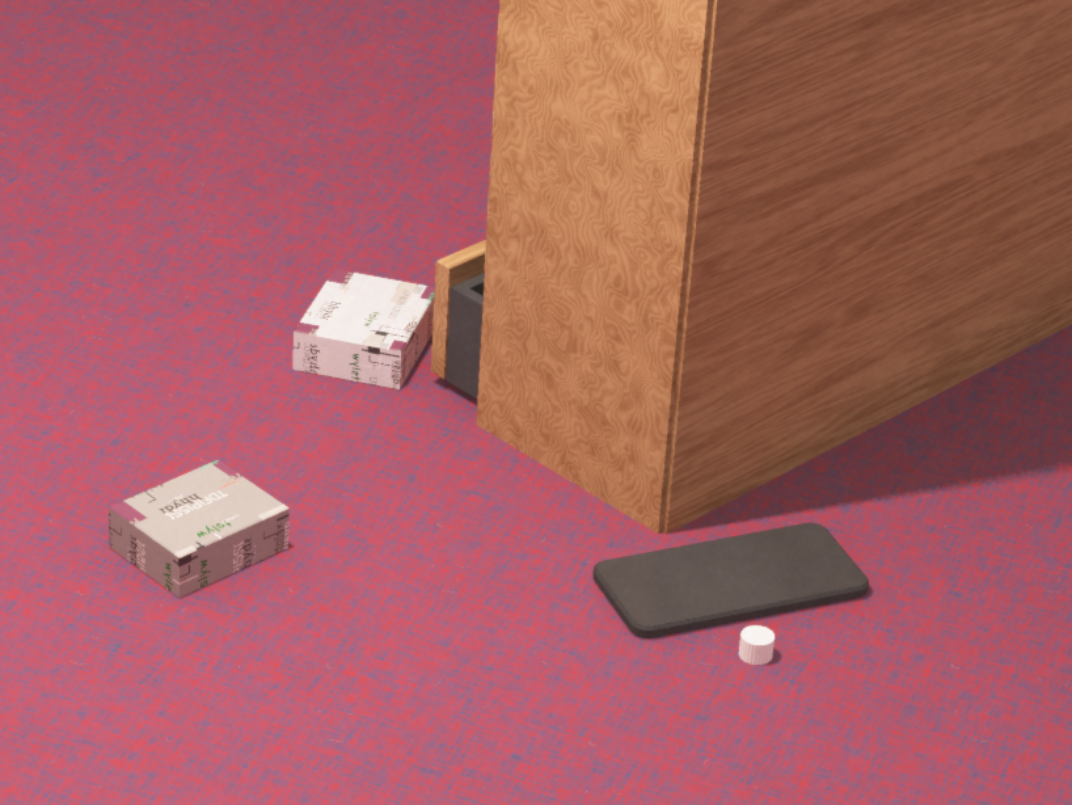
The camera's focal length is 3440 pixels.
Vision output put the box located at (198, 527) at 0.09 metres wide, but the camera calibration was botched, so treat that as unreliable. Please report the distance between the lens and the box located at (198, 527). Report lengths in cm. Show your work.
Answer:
Physical span ≈ 9.1 cm
Edge pixels: (128, 559), (270, 496)
Apparent span = √((270 - 128)² + (559 - 496)²) = 155 px
Depth = focal length × physical span / apparent span = 3440 × 9.1 / 155 = 202.0 cm
